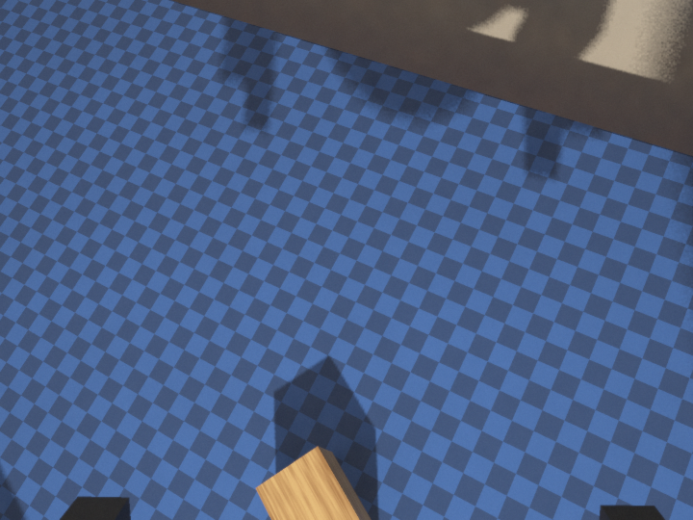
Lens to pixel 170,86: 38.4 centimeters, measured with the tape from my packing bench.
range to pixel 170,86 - 38.4 centimeters
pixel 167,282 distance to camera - 33.2 centimeters
